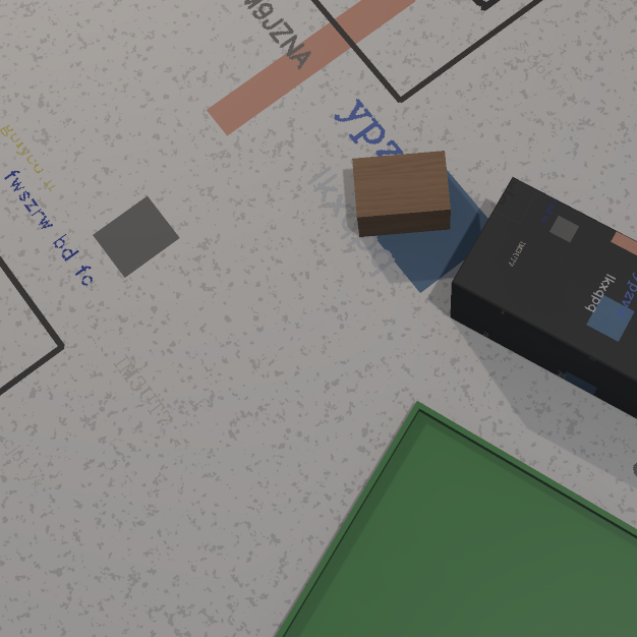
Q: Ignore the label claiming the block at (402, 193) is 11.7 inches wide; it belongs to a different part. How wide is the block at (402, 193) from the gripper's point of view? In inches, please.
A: ~2 inches
